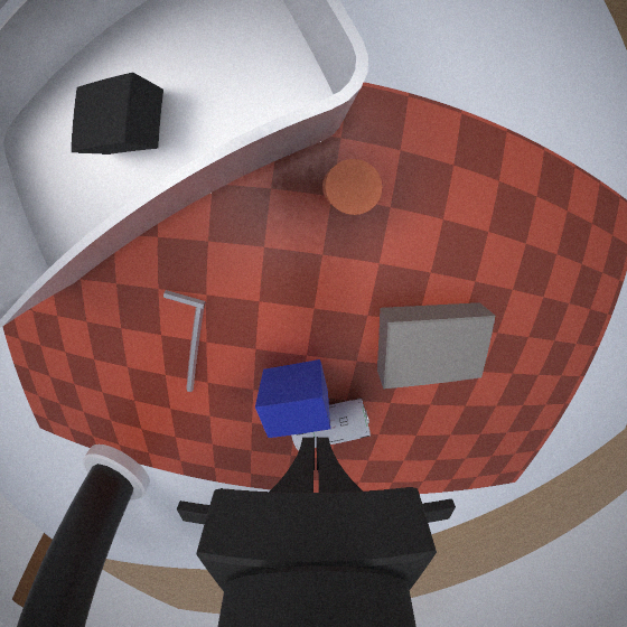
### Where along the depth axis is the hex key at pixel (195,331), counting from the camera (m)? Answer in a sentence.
I'd estimate 0.221 m.

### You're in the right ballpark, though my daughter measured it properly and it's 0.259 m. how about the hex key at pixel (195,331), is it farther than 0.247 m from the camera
Yes.

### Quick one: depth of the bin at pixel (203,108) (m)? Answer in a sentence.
The depth is 0.188 m.

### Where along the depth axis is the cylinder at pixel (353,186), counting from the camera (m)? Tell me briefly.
0.178 m.

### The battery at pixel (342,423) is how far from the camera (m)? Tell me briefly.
0.267 m.

